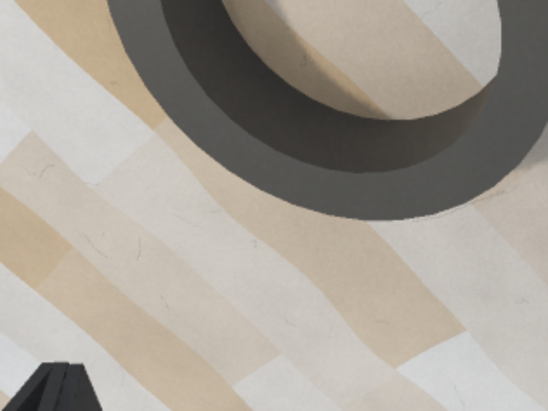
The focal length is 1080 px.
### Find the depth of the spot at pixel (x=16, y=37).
30.1 cm

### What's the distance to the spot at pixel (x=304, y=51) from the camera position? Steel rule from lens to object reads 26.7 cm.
26.7 cm

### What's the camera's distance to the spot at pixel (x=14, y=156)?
32.9 cm

